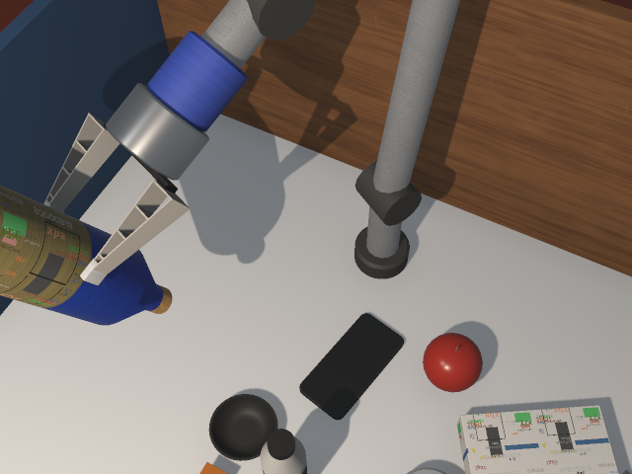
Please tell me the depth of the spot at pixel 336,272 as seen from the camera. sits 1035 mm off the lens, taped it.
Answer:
1035 mm.
